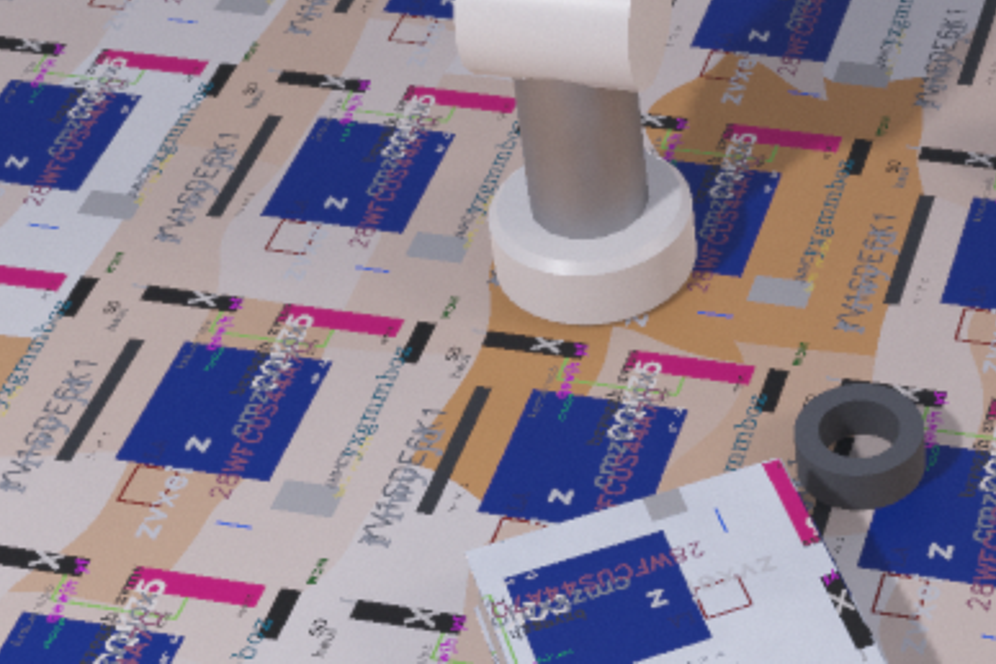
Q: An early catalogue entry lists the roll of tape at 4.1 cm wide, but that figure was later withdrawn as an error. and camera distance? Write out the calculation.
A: True size: about 4.9 cm
Edge pixels: (796, 446), (922, 446)
Apparent size = 922 - 796 = 126 px
Focal length: about 3030 px
Distance from the camera = focal length * true size / apparent size = 3030 * 4.9 / 126 = 117.8 cm
